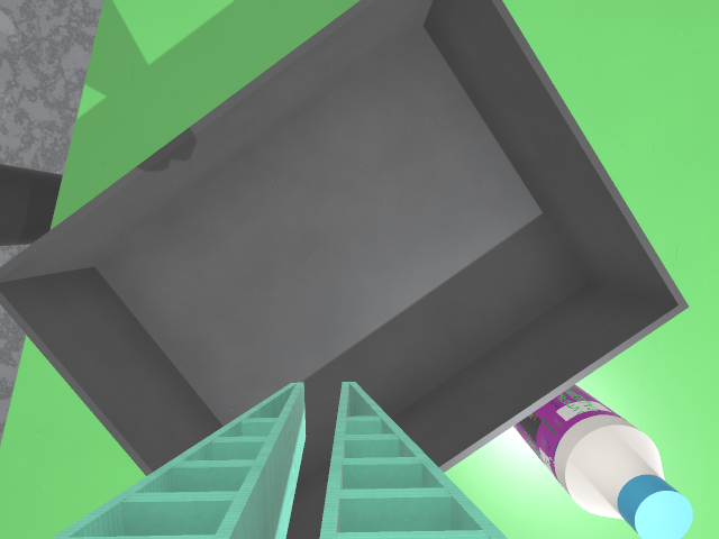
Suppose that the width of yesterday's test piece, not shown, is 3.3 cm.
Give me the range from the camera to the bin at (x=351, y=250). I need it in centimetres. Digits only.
30.4
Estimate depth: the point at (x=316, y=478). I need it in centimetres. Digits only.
31
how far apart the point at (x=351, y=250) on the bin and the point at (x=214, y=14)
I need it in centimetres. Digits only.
19.5
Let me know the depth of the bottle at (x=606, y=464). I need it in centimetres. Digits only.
22.3
